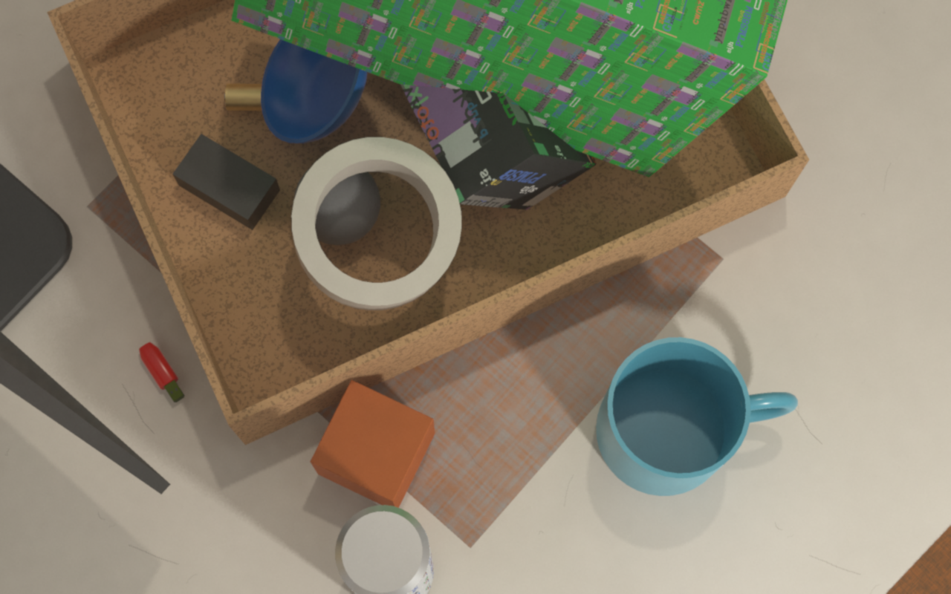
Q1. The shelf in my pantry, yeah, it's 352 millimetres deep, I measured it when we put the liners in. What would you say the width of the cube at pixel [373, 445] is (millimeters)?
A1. 61 millimetres

